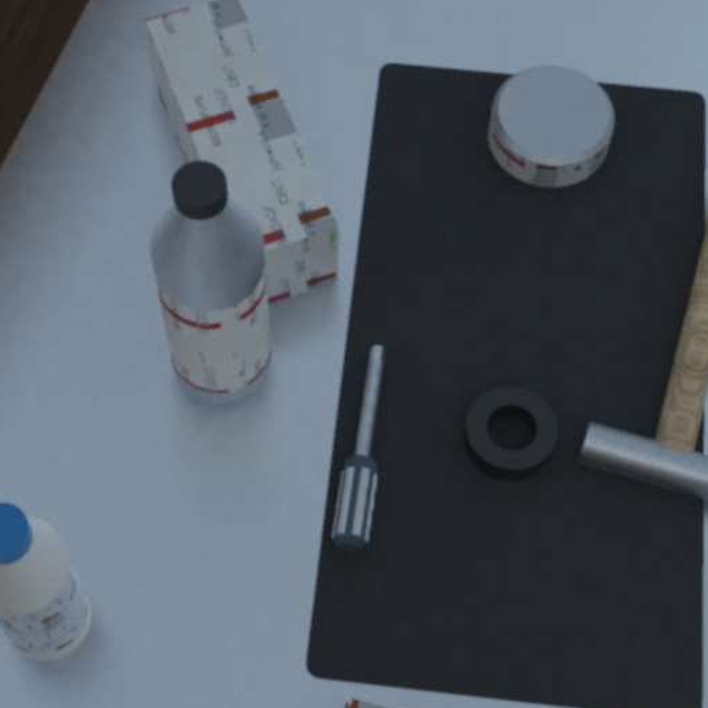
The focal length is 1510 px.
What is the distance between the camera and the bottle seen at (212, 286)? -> 85.1 cm
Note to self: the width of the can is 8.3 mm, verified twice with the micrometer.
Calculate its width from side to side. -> About 8.3 cm, going by the photo. Is 8.3 mm a typo?
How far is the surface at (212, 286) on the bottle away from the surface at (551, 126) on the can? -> 31.3 cm
